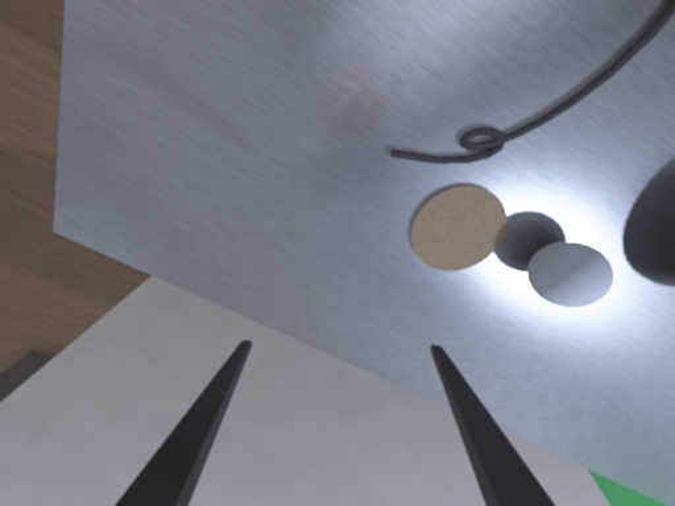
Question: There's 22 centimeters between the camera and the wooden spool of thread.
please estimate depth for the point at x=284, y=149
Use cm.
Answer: 24.4

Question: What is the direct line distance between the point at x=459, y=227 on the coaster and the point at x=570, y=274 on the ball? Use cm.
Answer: 9.6

